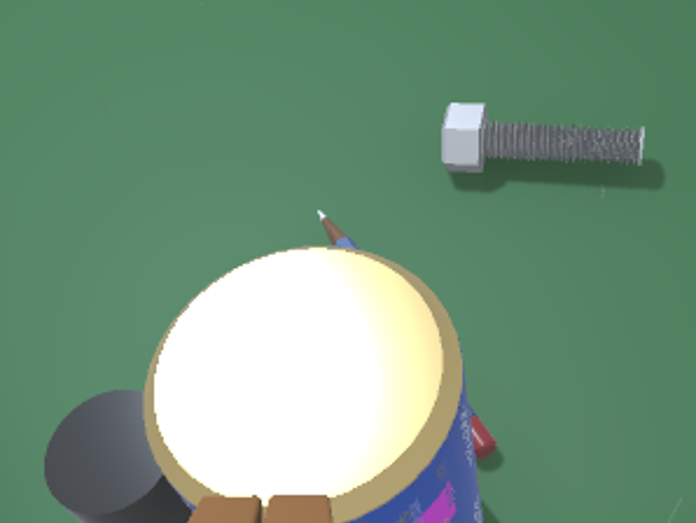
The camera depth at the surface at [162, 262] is 0.37 m.
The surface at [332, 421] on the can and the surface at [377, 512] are 0.02 m apart.
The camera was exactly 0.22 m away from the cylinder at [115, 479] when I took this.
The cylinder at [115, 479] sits 0.22 m from the camera.
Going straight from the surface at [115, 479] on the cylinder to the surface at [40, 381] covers 0.13 m.
